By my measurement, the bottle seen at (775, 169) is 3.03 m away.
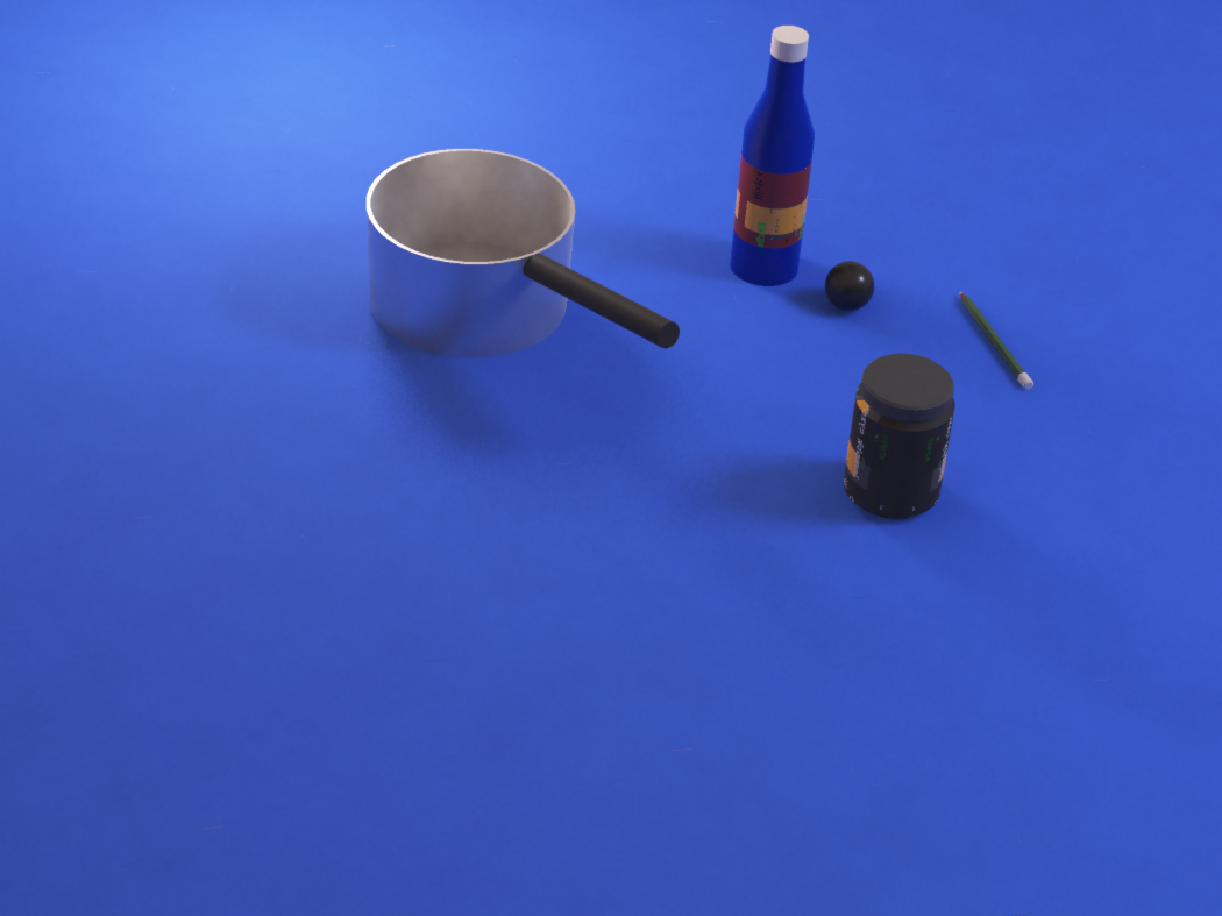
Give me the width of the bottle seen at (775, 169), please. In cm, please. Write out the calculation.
Distance from the camera ≈ 303.0 cm (given)
Endpoints: (741, 151), (812, 159)
Apparent span = √((812 - 741)² + (159 - 151)²) = 71 px
Focal length ≈ 2690 px
Physical span = distance from the camera · apparent span / focal length = 303.0 · 71 / 2690 = 8.0 cm
